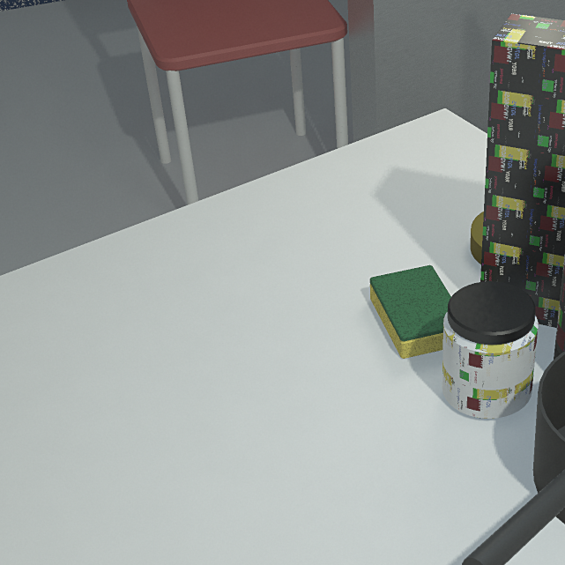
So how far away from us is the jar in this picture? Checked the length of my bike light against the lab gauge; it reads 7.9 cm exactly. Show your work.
Physical size ≈ 12.9 cm
Endpoints: (487, 418), (491, 281)
Apparent size = sqrt((491 - 487)^2 + (418 - 281)^2) = 137 px
Focal length ≈ 1110 px
Depth = focal length * physical size / apparent size = 1110 * 12.9 / 137 = 104.5 cm
